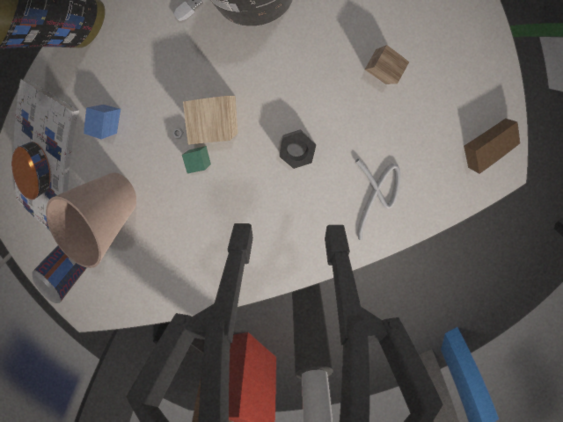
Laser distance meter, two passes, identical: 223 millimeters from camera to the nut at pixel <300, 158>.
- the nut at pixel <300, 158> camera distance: 223 millimeters
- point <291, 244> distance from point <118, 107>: 268 millimeters
